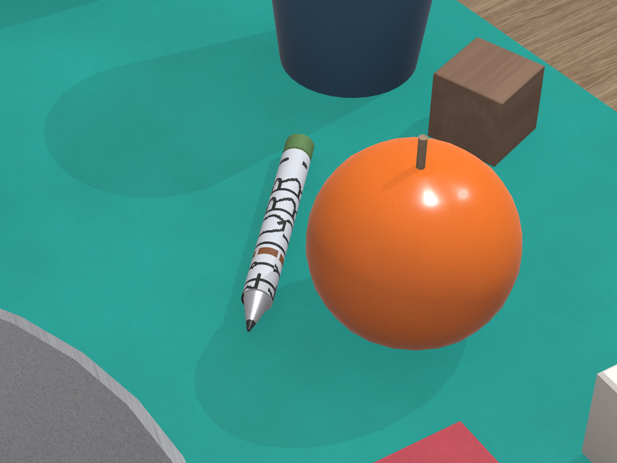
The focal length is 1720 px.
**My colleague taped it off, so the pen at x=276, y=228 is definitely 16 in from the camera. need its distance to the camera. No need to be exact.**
16 in

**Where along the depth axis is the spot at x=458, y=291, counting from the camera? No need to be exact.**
14 in

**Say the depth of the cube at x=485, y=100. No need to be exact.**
17 in

